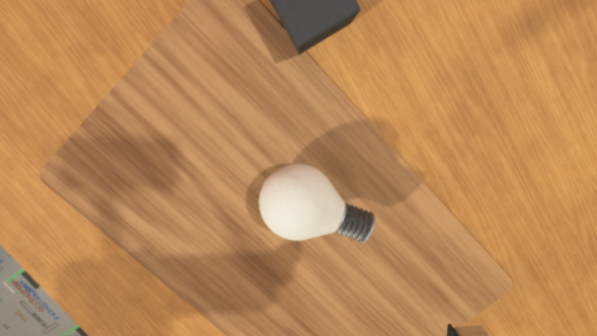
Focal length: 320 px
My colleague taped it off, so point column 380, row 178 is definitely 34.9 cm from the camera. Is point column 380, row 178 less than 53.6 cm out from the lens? yep
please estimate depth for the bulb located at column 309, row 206 around 28 cm
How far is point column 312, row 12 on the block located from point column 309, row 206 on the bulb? around 16.1 cm
